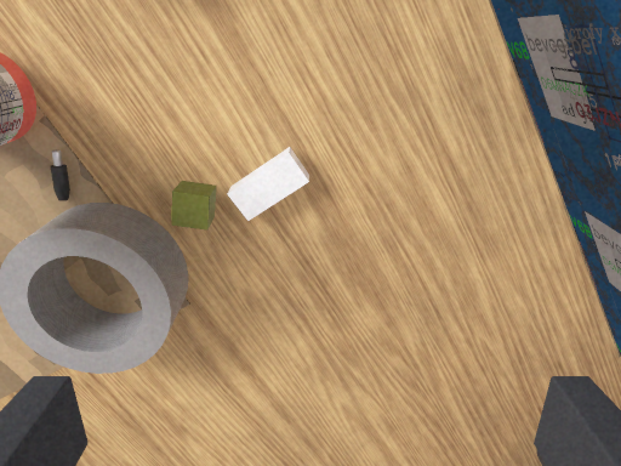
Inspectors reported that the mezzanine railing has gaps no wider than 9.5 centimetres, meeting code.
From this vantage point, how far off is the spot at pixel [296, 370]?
38.7 centimetres

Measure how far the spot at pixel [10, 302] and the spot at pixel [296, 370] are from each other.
22 centimetres

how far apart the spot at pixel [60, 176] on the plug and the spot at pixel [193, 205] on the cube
9.5 centimetres

